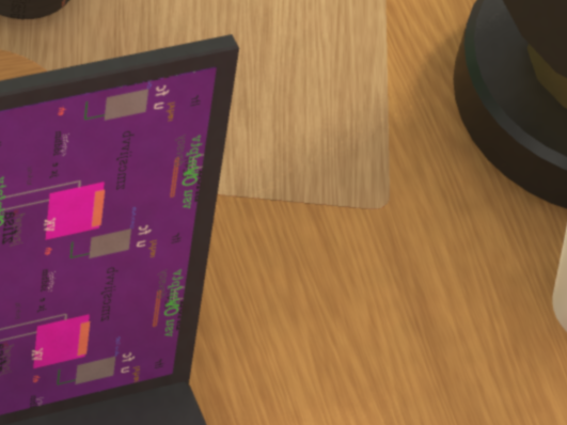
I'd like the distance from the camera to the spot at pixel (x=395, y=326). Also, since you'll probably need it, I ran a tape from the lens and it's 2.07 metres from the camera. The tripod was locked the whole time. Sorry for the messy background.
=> 2.07 metres.
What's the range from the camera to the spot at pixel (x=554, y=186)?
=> 2.13 metres.
